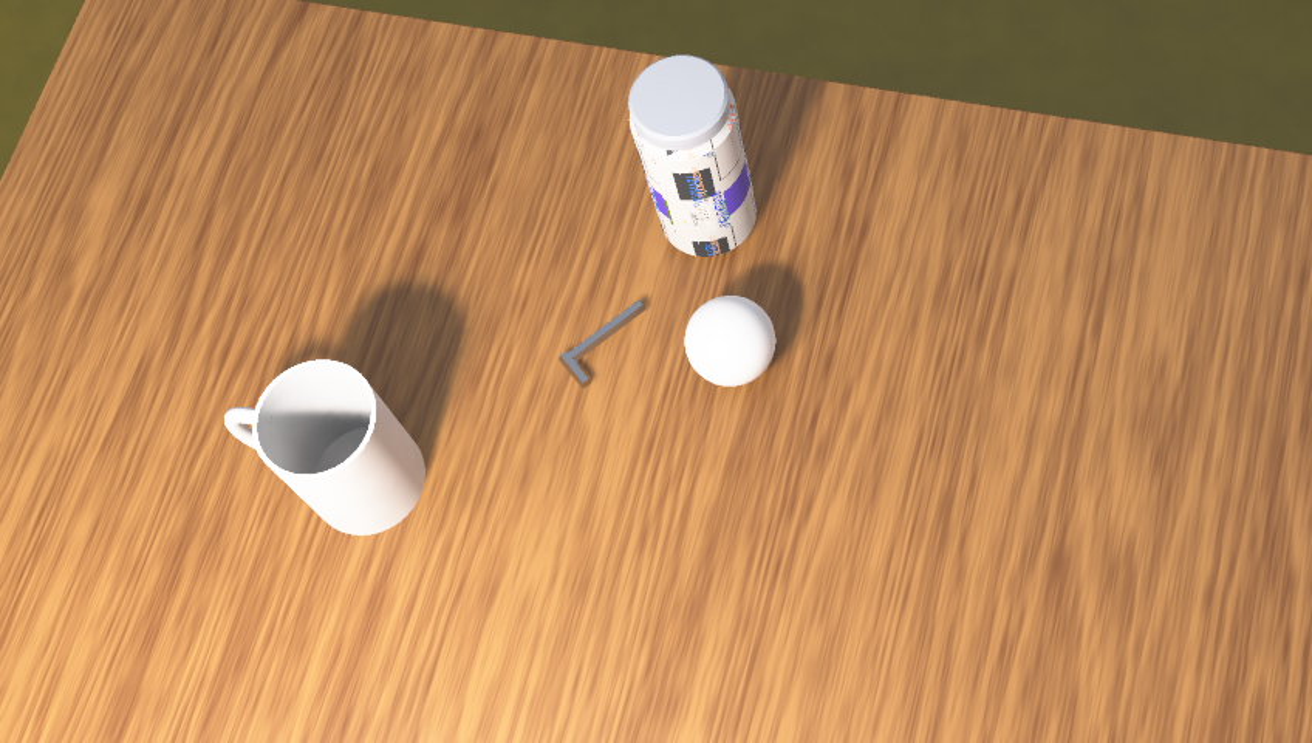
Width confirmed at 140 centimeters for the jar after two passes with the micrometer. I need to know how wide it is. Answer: About 6 centimeters, going by the photo. Is 140 centimeters a typo?
